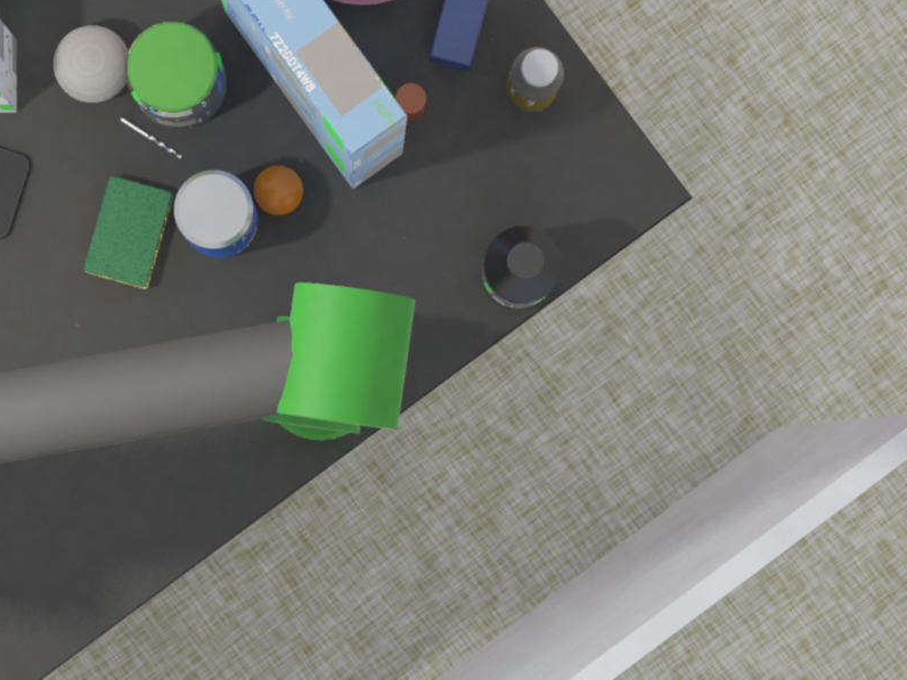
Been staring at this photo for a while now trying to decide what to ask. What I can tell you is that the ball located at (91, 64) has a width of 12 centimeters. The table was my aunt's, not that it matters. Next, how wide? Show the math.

Real span = 12.0 cm (from the question)
There's nothing to calculate: the width is 12.0 cm.
